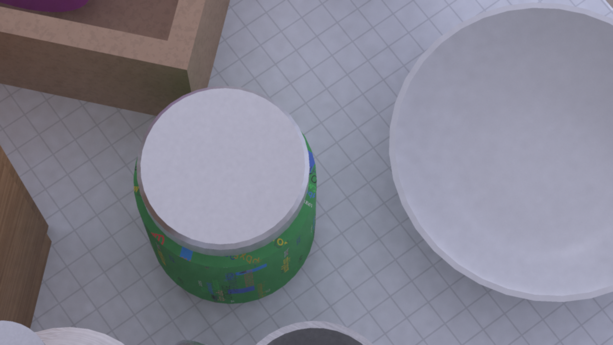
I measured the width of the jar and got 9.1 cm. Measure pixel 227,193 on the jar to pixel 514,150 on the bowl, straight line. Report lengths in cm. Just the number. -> 19.6
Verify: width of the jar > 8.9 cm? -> Yes.
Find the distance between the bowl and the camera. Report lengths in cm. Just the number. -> 82
